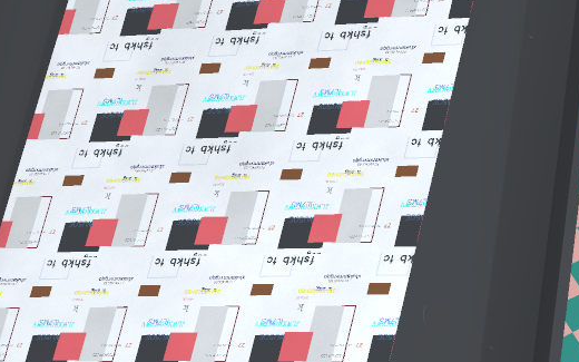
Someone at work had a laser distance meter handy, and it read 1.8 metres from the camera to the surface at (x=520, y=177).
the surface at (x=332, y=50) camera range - 1.71 metres
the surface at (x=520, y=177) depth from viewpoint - 1.8 metres
